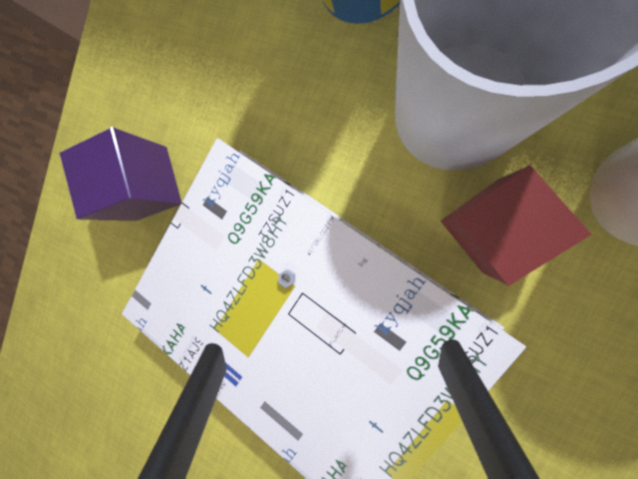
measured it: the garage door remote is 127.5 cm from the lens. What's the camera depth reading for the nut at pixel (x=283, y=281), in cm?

Its depth is about 18.2 cm.

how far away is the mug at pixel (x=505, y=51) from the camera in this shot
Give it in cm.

The depth is 17.2 cm.

